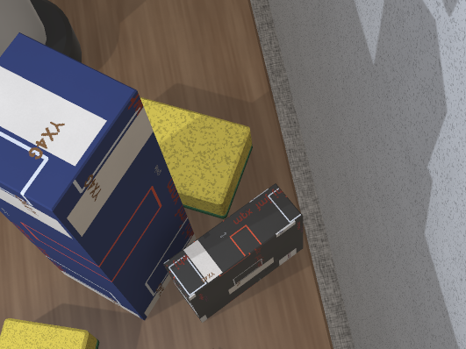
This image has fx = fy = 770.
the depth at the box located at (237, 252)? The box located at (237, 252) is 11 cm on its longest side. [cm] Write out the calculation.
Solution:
True size = 11.0 cm (your figure)
Edge pixels: (181, 294), (297, 209)
Apparent size = sqrt((297 - 181)**2 + (294 - 209)**2) = 144 px
Distance = focal length * true size / apparent size = 770 * 11.0 / 144 = 58.8 cm
